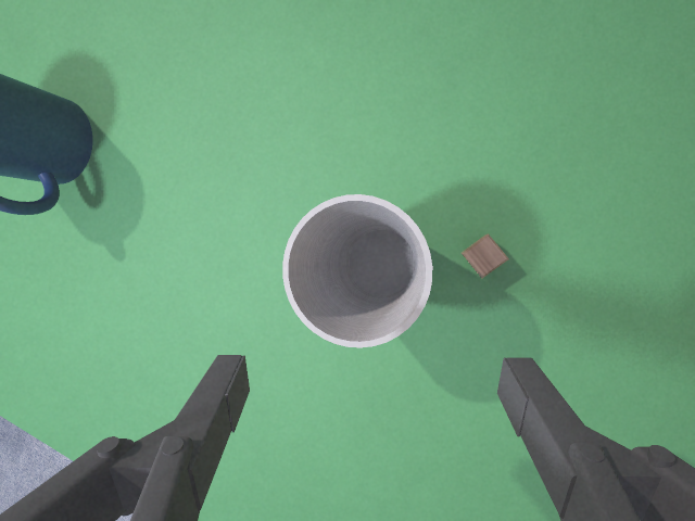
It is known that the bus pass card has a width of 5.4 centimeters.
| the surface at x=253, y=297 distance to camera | 29.6 centimeters. |
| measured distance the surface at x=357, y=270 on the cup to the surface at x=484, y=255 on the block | 8.6 centimeters. |
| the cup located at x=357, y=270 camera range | 27.1 centimeters. |
